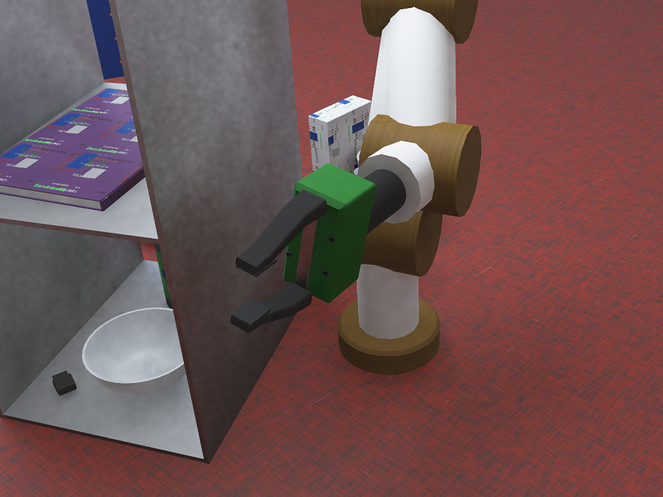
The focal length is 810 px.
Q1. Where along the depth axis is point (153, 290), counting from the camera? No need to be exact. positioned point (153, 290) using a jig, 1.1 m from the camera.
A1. 1.1 m

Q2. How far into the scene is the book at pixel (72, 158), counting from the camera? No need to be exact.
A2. About 0.81 m

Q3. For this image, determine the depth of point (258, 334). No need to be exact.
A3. About 0.93 m

